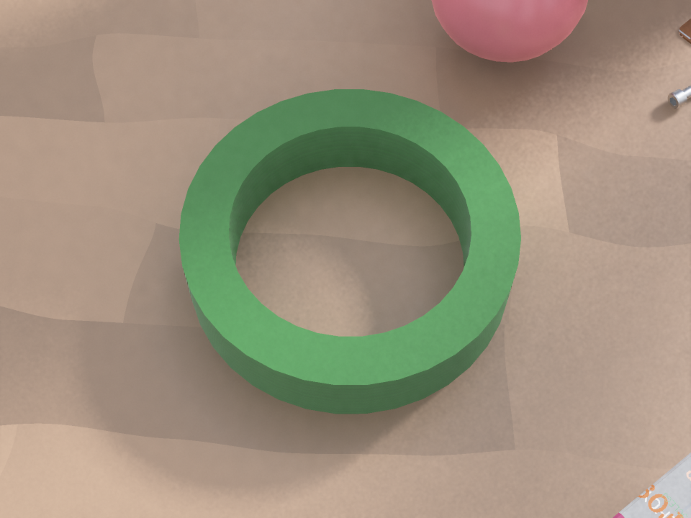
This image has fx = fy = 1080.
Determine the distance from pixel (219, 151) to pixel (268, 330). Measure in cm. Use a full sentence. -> Between pixel (219, 151) and pixel (268, 330), the distance is 6.7cm.
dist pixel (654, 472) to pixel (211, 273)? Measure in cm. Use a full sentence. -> Measured in 3D, the distance from pixel (654, 472) to pixel (211, 273) is 14.7cm.
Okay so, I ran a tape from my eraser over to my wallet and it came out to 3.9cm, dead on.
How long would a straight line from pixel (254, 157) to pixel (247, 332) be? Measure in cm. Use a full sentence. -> A straight line from pixel (254, 157) to pixel (247, 332) would be 6.2cm long.
